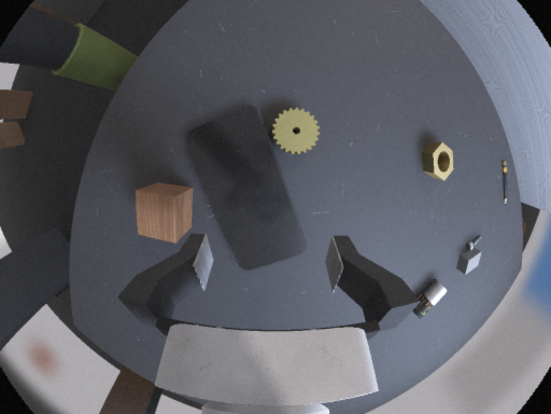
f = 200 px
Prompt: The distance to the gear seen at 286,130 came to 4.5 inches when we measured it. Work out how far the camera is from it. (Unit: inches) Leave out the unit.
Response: 4.5

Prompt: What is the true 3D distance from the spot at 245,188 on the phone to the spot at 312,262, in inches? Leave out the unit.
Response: 3.1

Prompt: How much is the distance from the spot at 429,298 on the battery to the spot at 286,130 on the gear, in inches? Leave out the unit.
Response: 8.8

